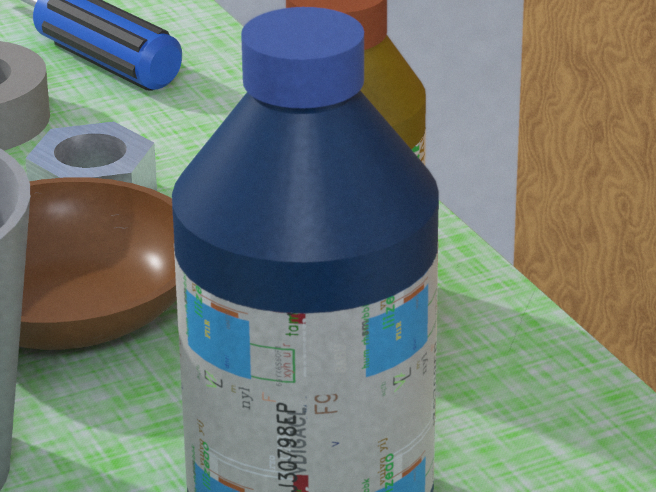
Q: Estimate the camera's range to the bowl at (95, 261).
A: 72.7 centimeters
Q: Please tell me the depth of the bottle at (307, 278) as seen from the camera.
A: 53.8 centimeters
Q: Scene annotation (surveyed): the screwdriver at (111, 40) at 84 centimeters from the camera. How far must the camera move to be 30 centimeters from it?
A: 54 centimeters
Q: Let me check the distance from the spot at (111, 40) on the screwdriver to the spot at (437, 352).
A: 22.2 centimeters
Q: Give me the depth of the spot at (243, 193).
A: 54 centimeters
